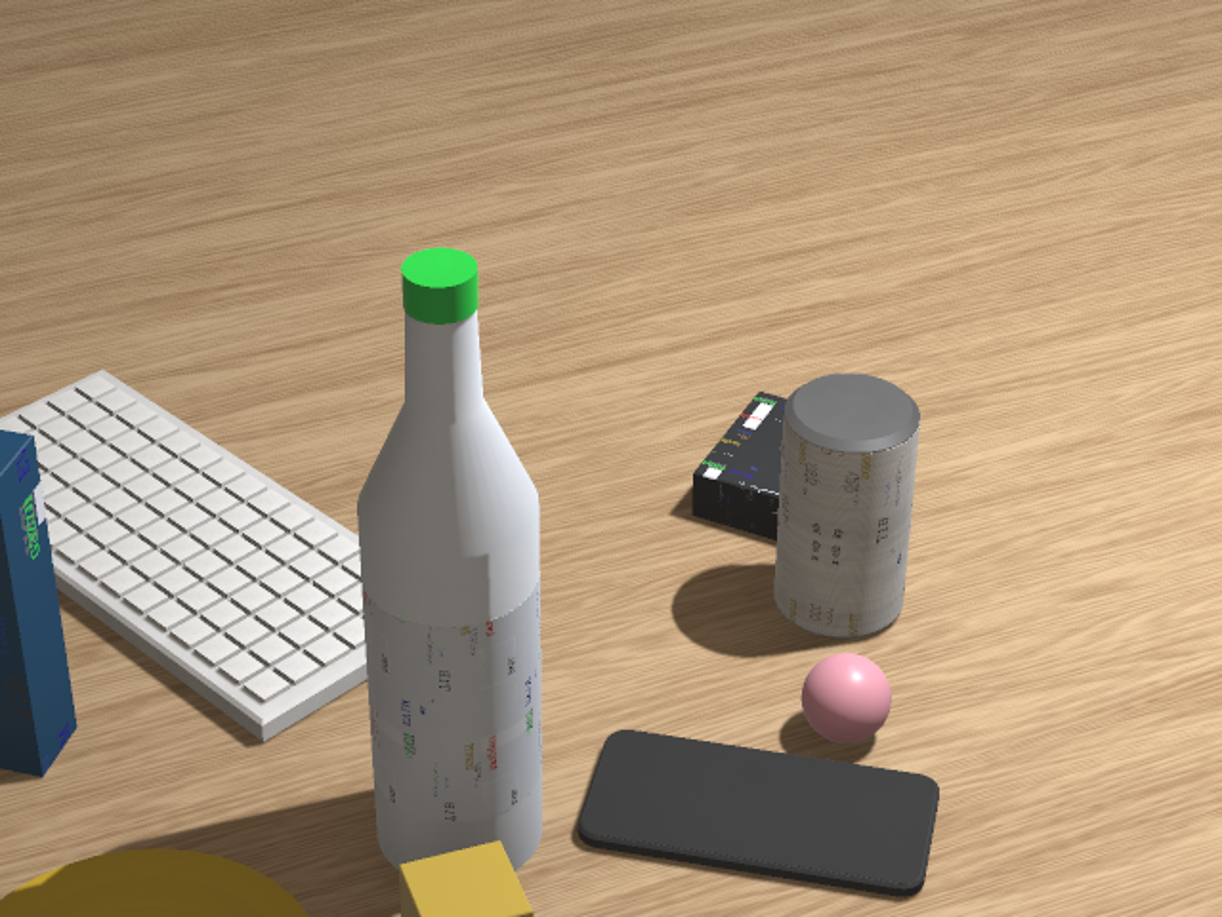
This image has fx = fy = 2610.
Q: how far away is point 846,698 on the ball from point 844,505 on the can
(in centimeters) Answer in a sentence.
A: Taking depth into account, point 844,505 on the can and point 846,698 on the ball are 9.7 centimetres apart.
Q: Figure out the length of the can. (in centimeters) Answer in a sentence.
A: The longest visible dimension of the can is 13.3 centimetres.
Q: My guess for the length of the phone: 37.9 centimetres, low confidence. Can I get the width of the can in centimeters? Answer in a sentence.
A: Width-wise, the can comes in at 6.4 centimetres.
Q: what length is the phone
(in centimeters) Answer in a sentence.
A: The true length of the phone, not its pixel size, is 15.8 centimetres.
